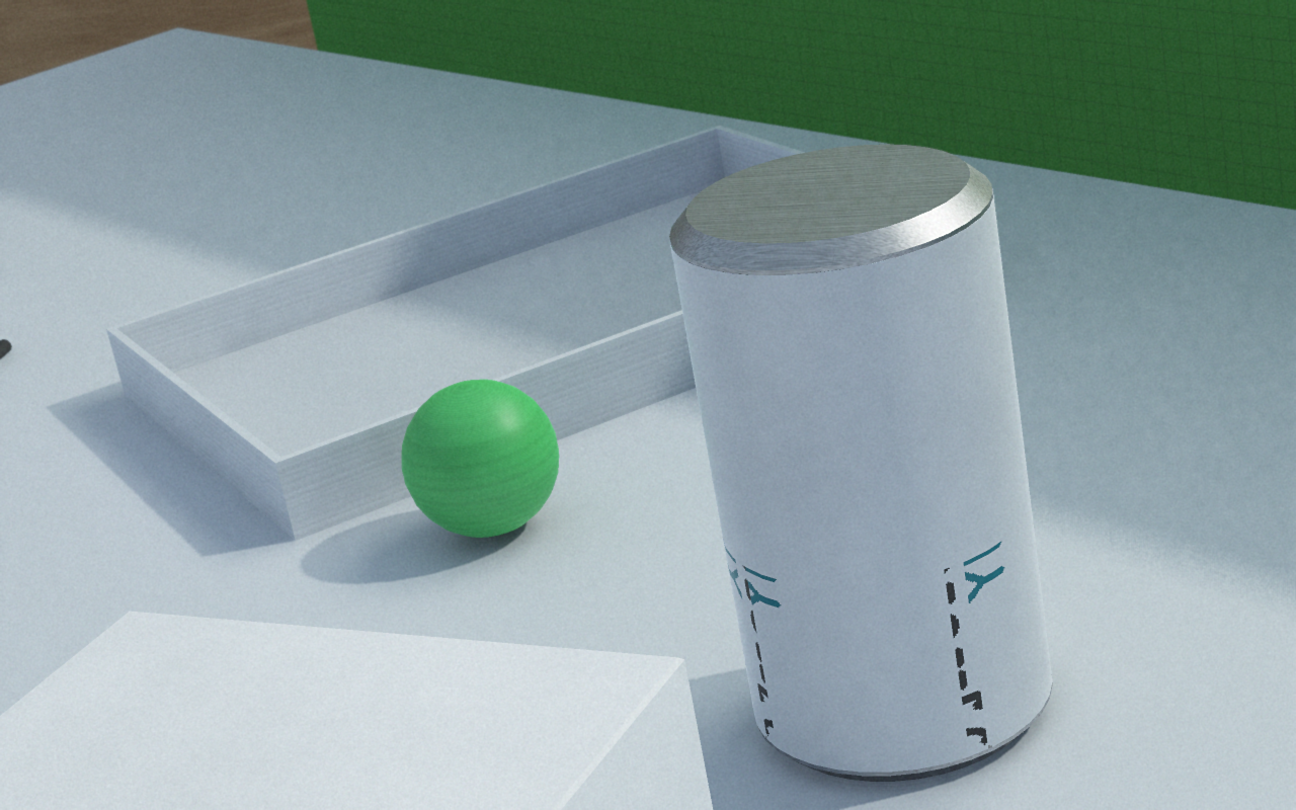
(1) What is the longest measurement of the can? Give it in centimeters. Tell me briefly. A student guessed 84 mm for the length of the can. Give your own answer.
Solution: My estimate is 13.3 cm.
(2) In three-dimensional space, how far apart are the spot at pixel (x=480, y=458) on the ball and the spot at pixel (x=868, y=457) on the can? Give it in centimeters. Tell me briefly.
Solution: About 17.8 cm.
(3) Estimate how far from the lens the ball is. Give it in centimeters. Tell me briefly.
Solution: About 61.9 cm.
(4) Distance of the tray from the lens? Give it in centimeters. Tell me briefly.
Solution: 79.2 cm.
